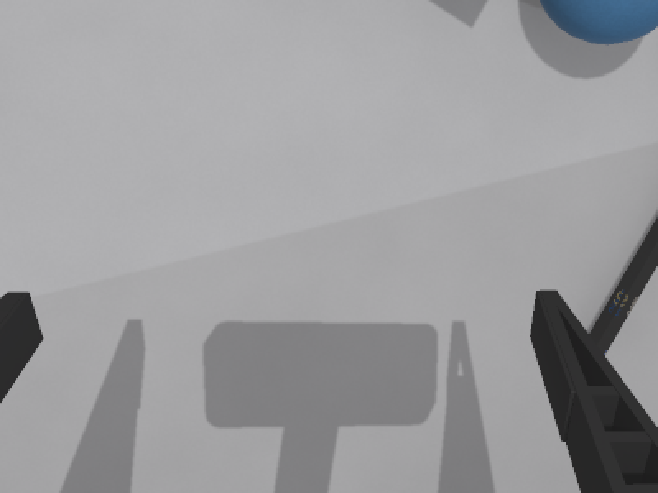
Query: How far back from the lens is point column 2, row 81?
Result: It's about 0.185 meters away.
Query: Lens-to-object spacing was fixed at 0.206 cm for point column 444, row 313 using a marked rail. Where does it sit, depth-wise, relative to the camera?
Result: About 0.206 meters, going by the photo. Is 0.206 cm a typo?
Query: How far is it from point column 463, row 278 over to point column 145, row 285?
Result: It comes to 0.091 meters.
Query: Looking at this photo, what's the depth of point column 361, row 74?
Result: Looks like 0.191 meters.
